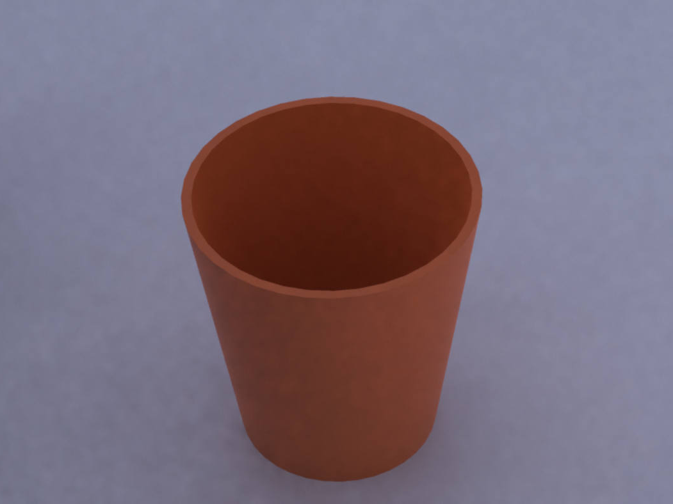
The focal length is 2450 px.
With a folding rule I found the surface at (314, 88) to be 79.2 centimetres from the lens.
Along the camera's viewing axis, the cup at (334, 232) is 68.3 centimetres out.
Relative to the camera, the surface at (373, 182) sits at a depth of 67.2 centimetres.
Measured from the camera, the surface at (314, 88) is 79.2 centimetres away.
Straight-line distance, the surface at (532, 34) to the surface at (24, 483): 24.5 centimetres.
